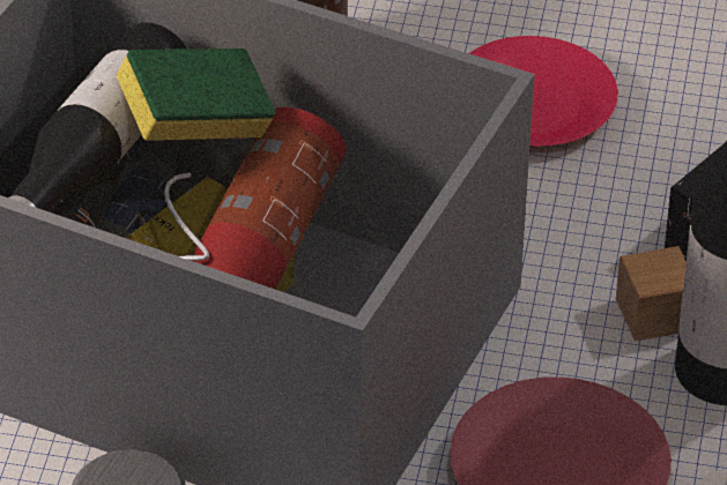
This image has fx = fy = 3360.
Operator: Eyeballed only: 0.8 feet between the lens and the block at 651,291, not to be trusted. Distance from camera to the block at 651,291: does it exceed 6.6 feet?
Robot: yes
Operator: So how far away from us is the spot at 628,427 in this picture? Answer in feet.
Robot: 8.3
